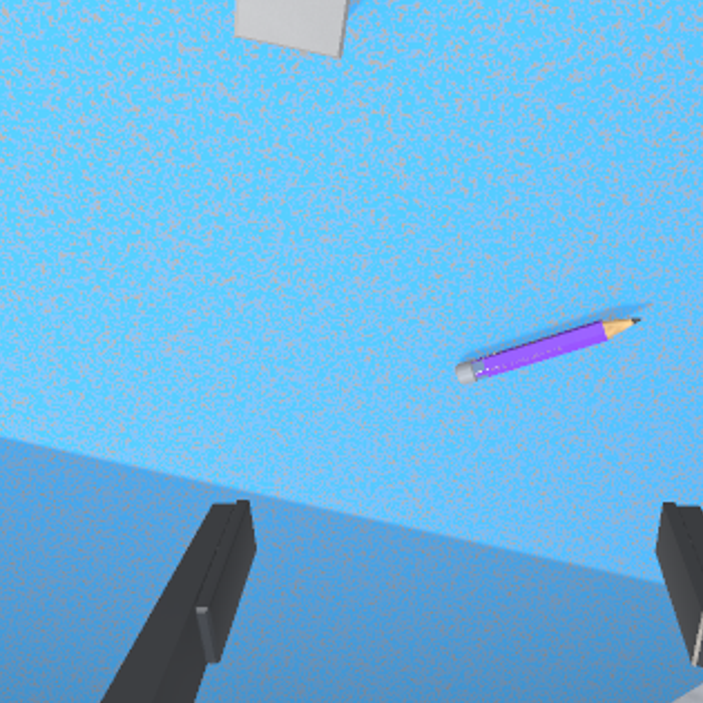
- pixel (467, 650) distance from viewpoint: 57.6 centimetres
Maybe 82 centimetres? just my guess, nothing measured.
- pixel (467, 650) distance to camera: 57.6 centimetres
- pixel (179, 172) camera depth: 29.3 centimetres
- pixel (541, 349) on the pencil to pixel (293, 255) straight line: 11.7 centimetres
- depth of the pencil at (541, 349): 33.7 centimetres
